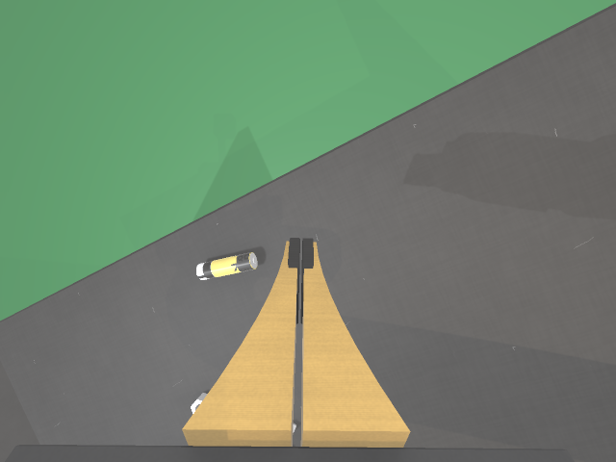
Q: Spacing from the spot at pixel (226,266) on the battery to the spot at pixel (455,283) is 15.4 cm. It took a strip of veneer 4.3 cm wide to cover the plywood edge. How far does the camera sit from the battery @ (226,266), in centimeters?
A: 22 cm
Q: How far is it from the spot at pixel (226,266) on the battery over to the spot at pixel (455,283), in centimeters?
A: 15.4 cm
